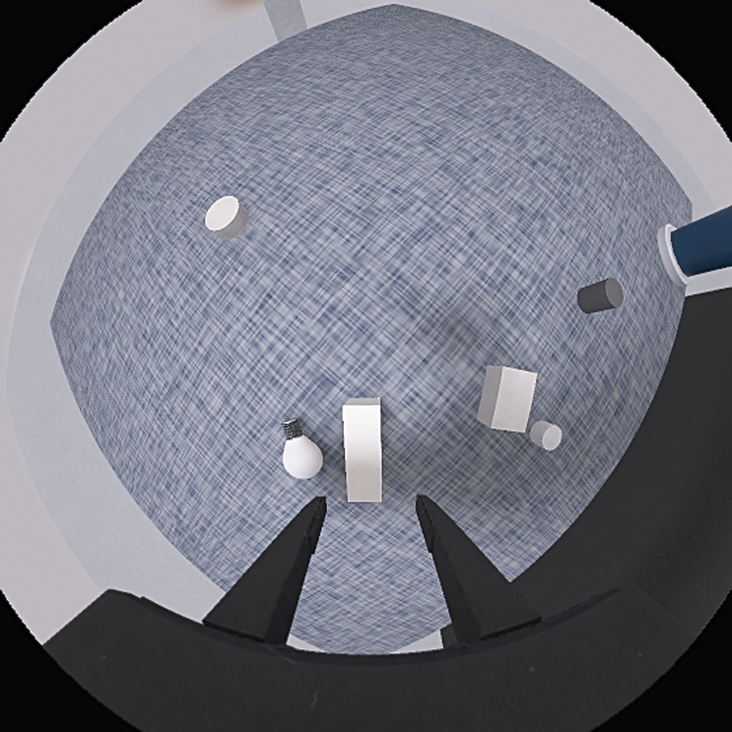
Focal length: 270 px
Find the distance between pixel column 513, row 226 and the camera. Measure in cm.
~19.1 cm.
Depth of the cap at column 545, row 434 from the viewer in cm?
~17.3 cm.
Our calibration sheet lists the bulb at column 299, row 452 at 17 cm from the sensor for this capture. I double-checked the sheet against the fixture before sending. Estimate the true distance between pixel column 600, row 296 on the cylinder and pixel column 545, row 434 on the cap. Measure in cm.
~11.9 cm.
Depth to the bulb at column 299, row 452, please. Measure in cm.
17 cm.
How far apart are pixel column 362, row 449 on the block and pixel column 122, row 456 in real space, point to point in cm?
~30.4 cm.
